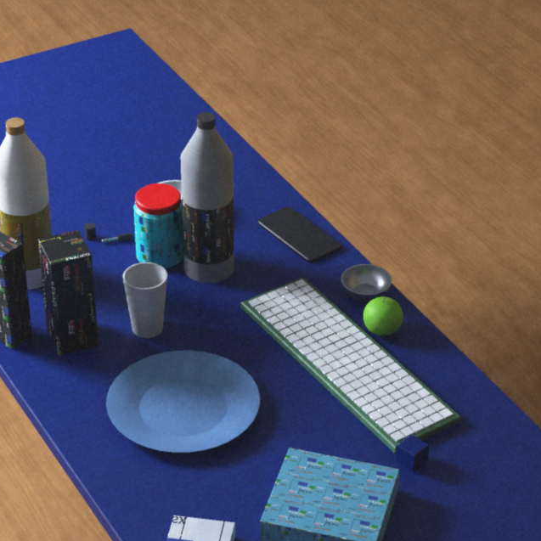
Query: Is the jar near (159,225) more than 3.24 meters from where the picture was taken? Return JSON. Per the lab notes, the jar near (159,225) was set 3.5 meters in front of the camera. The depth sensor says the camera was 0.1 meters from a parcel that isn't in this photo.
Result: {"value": true}
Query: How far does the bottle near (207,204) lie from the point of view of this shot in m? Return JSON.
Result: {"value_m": 3.42}
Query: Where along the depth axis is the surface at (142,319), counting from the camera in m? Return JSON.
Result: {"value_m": 3.36}
